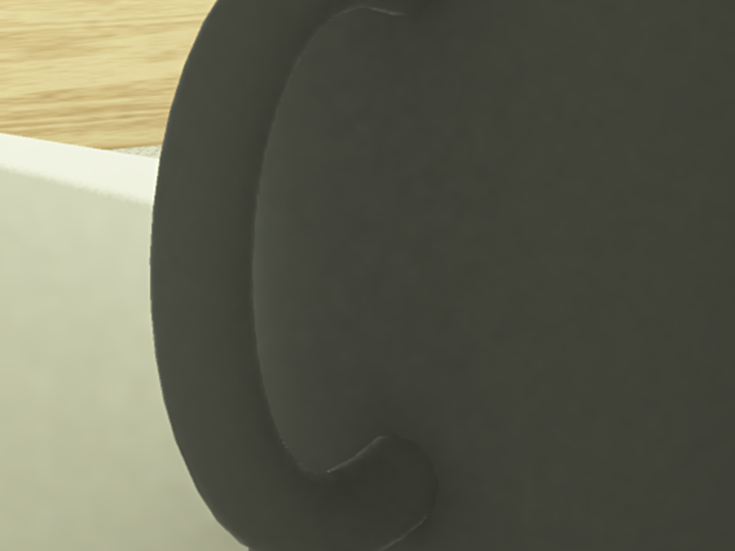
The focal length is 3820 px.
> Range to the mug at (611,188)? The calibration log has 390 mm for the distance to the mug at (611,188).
390 mm
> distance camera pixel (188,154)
around 369 mm
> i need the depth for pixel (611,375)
around 396 mm
